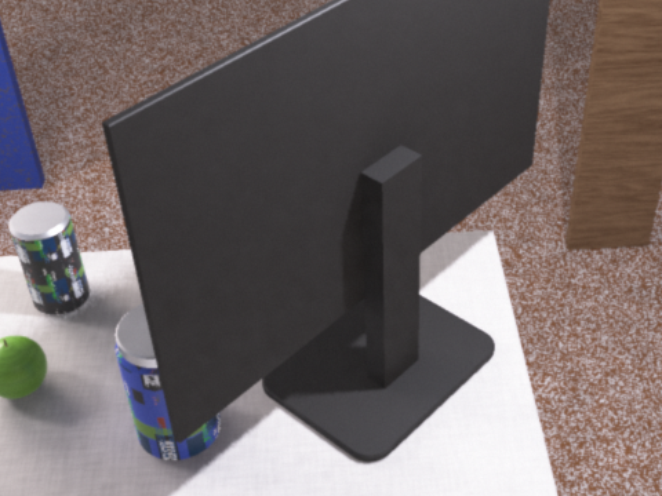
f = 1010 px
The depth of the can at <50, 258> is 111.6 cm.
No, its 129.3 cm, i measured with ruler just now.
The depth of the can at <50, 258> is 129.3 cm.
